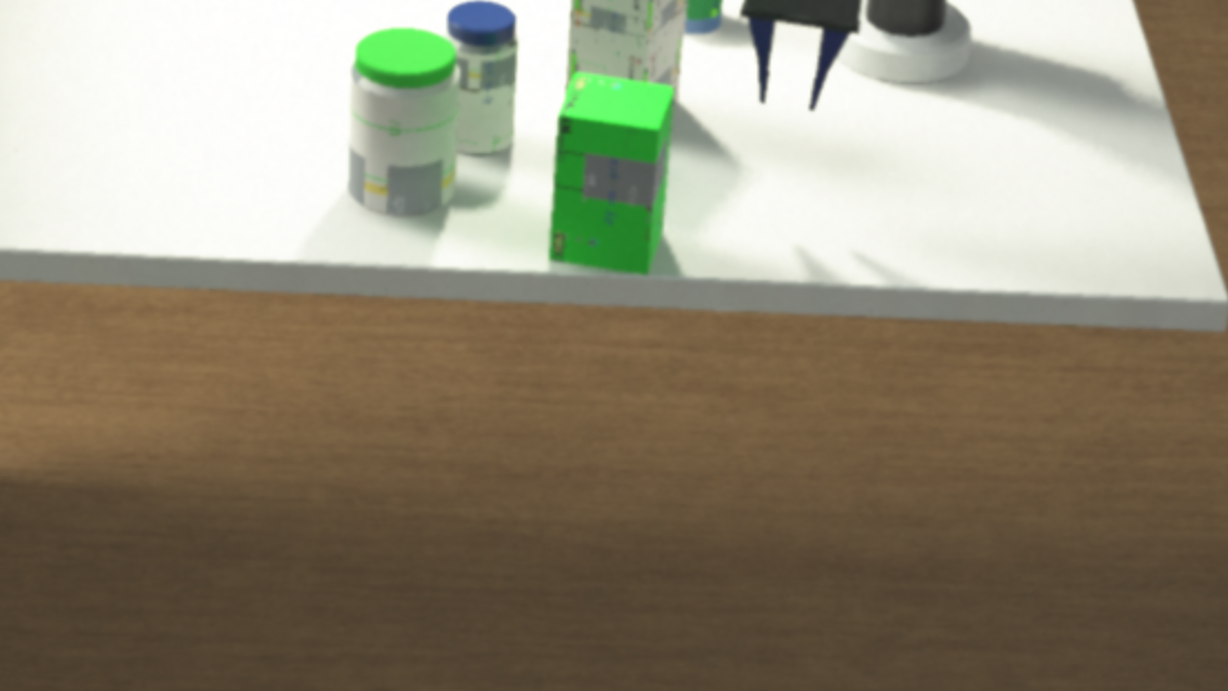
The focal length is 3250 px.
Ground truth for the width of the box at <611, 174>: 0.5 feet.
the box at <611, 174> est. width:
0.5 feet
